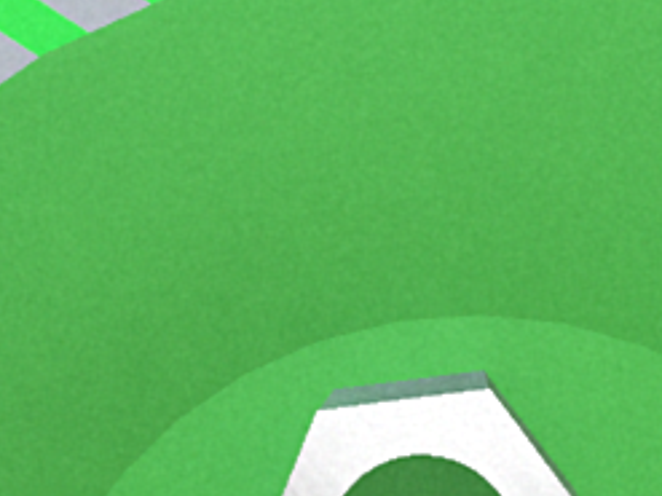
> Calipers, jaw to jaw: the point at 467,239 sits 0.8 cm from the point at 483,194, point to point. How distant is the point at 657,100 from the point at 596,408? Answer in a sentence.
It comes to 5.1 cm.
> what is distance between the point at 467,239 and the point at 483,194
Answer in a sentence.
The answer is 0.8 cm.
